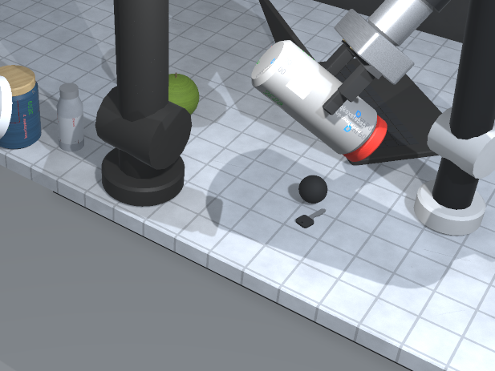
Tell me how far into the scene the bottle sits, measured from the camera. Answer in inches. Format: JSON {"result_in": 51.7}
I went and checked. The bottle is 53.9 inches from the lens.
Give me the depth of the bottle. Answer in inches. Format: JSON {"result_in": 53.9}
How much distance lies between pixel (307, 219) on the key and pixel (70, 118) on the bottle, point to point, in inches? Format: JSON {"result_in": 16.5}
